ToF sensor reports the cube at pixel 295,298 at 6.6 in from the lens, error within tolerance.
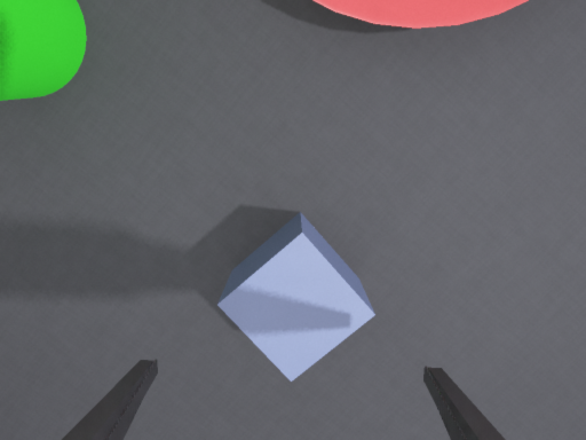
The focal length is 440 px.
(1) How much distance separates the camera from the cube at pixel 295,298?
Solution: 6.6 in
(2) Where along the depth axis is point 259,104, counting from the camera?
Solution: About 7.7 in
